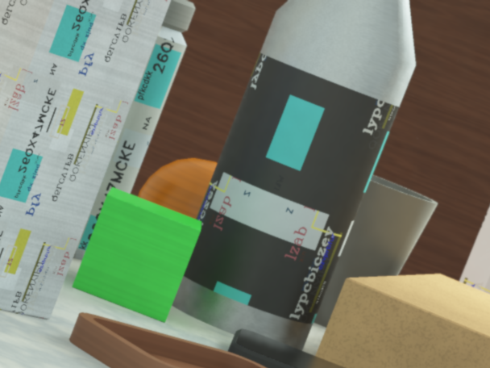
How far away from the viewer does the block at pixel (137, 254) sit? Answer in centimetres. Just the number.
113.6
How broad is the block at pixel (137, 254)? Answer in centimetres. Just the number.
4.4
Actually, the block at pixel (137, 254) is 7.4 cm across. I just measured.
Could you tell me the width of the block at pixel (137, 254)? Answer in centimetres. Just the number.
7.4
